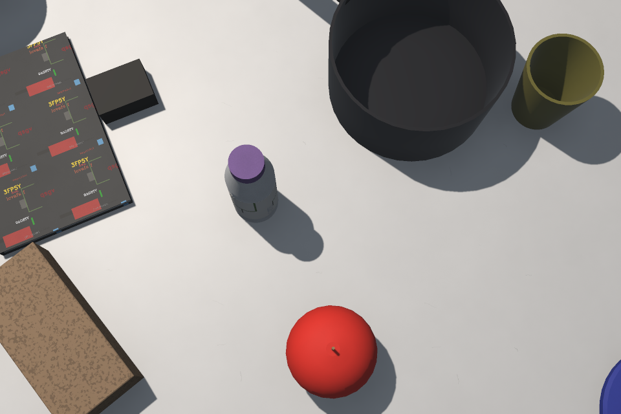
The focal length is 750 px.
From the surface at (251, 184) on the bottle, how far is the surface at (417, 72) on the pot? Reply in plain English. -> That's roughly 24.4 cm.
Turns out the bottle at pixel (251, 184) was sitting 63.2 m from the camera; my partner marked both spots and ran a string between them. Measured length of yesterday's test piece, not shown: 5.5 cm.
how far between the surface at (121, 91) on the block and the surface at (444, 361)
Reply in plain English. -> Somewhere around 40.7 cm.
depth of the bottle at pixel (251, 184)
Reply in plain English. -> Roughly 63.2 cm. The 63.2 m figure must have the wrong number or unit.
